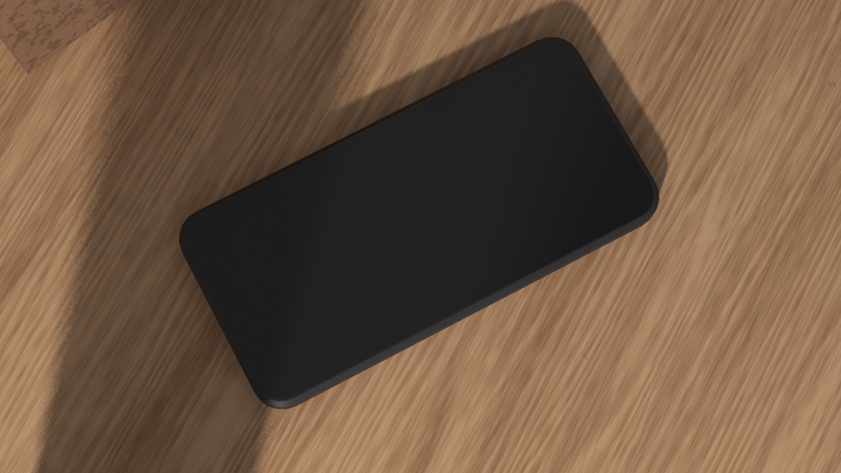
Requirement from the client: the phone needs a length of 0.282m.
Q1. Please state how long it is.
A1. 0.142m

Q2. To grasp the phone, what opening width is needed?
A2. 0.069m

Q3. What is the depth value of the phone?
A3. 0.542m

